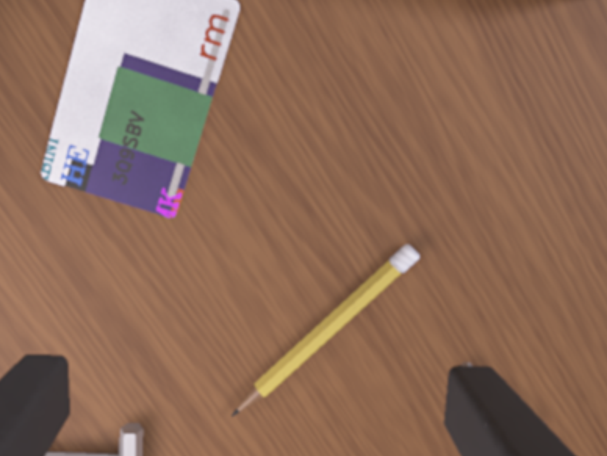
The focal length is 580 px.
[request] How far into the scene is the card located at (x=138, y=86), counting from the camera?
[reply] Somewhere near 211 mm.
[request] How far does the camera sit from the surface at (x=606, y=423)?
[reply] 268 mm or so.
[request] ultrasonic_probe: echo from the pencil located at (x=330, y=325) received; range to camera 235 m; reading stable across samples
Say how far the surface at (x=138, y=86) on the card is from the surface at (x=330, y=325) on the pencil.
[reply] I'd say 119 mm.
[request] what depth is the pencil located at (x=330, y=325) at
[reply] It looks closer to 235 mm, so I'd double-check that 235 m.
